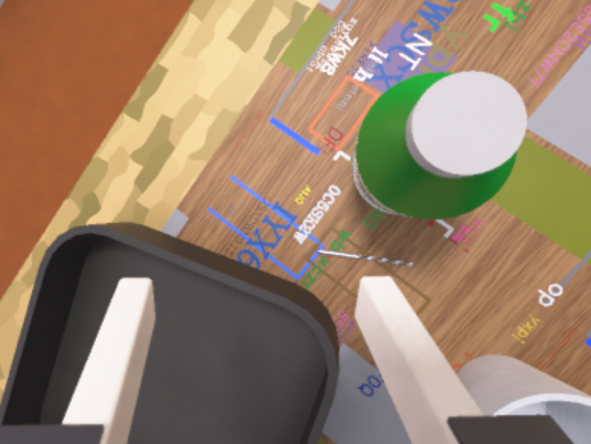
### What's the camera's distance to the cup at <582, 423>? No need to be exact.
Estimated at 9 inches.

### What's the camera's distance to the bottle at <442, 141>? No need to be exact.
The camera is 5 inches from the bottle at <442, 141>.

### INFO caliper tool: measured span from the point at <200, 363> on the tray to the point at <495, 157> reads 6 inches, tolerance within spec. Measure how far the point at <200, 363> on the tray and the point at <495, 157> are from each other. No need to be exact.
You said it's 6 inches.

